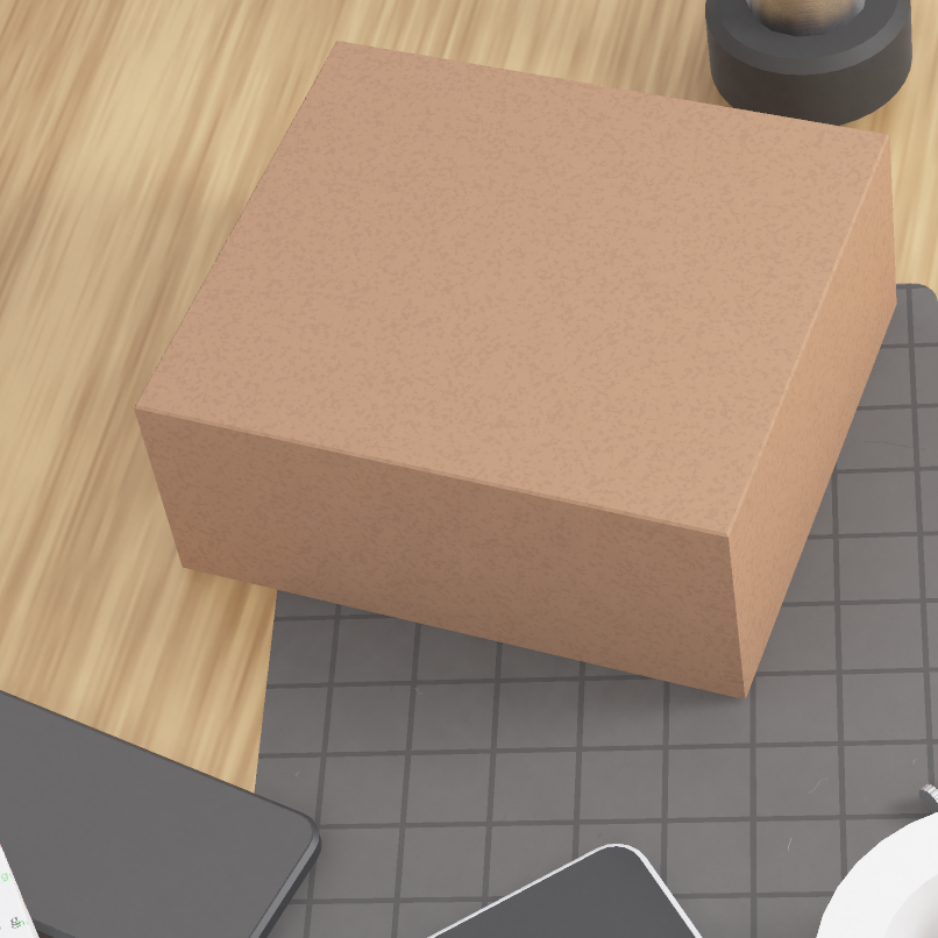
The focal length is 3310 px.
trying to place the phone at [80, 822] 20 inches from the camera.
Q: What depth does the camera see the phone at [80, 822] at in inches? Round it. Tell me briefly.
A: 40 inches.
